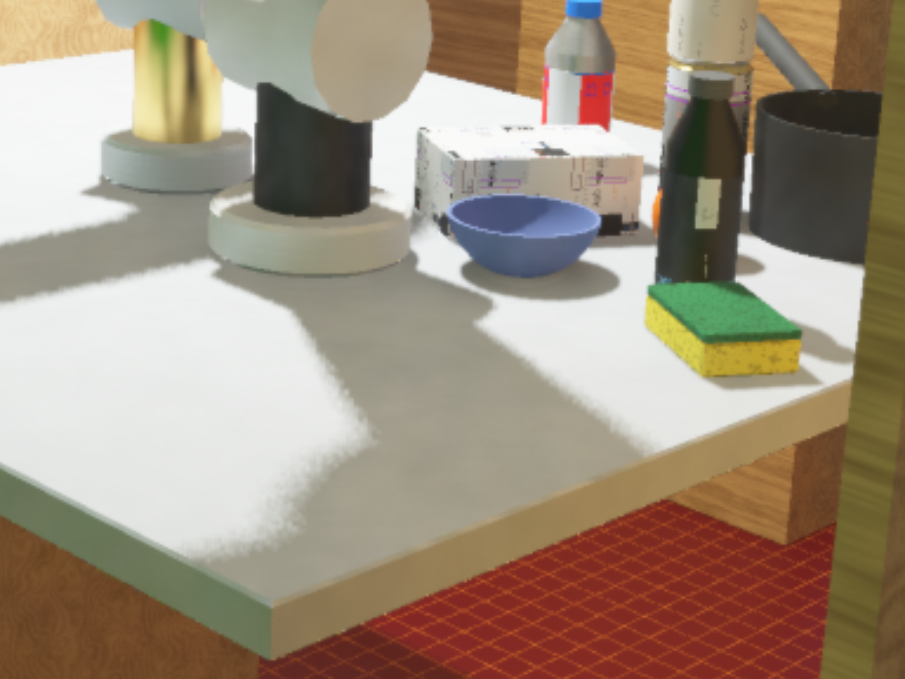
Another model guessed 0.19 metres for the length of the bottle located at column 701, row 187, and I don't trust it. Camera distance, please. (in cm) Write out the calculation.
Actual span ≈ 13.8 cm
Opposite edges: (694, 280), (713, 71)
Span in the image = √((713 − 694)² + (280 − 71)²) = 210 px
Focal length ≈ 2100 px
Depth = focal length × actual span ÷ span in the image = 2100 × 13.8 ÷ 210 = 138.0 cm
